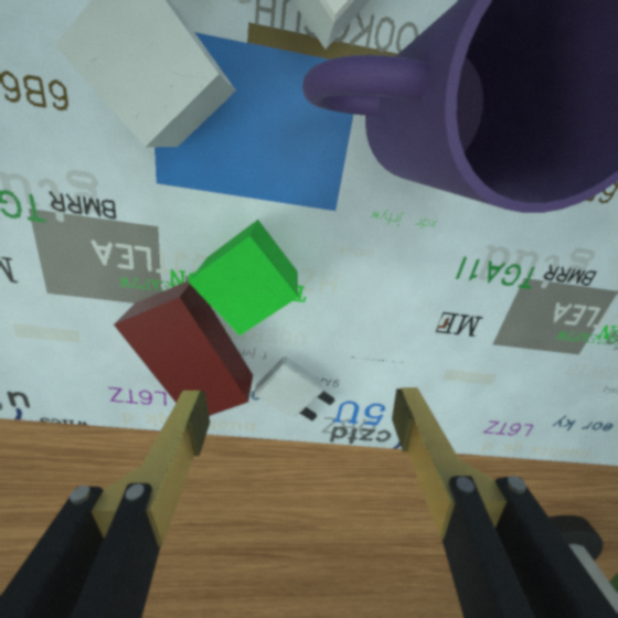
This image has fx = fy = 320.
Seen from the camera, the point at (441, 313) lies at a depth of 24 centimeters.
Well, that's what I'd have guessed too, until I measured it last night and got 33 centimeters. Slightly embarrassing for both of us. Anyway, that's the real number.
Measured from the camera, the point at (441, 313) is 33 centimeters away.
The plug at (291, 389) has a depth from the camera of 34 centimeters.
